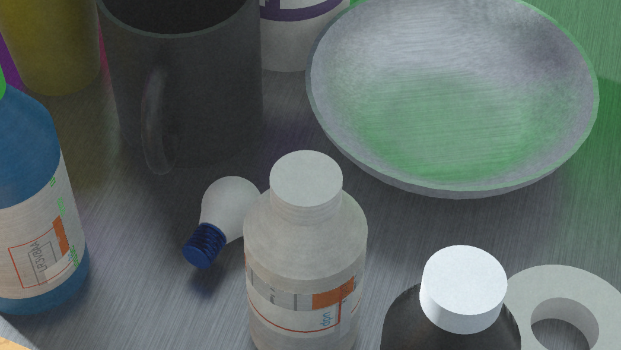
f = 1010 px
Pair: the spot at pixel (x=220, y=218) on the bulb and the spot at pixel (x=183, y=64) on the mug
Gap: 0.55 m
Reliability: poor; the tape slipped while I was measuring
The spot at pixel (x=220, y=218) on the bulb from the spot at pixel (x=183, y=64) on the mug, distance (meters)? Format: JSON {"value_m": 0.079}
